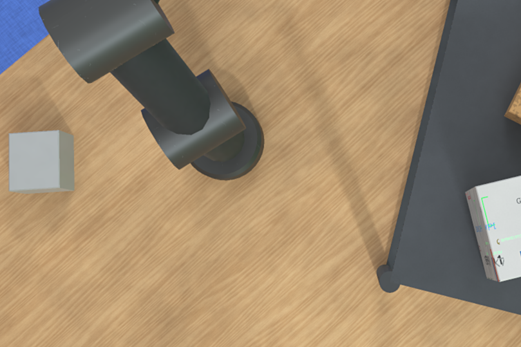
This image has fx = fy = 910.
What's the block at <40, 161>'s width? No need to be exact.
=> 0.07 m
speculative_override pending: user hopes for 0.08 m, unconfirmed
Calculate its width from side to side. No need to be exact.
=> 0.07 m
